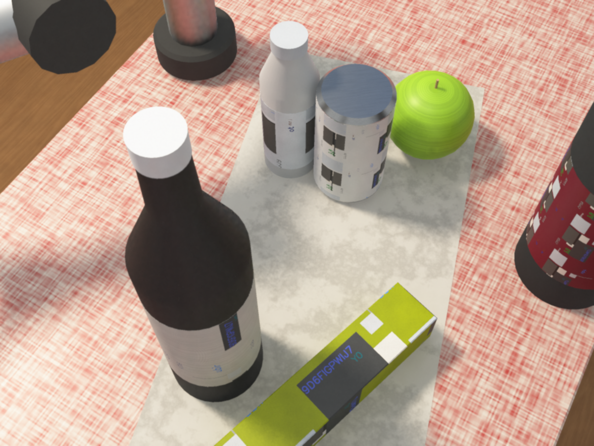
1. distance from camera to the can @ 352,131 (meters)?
0.575 metres
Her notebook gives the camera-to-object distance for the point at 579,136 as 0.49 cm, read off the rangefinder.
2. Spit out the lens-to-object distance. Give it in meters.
That 0.49 cm doesn't fit this picture. I'd estimate 0.494 metres.
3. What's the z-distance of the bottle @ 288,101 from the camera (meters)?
0.59 metres
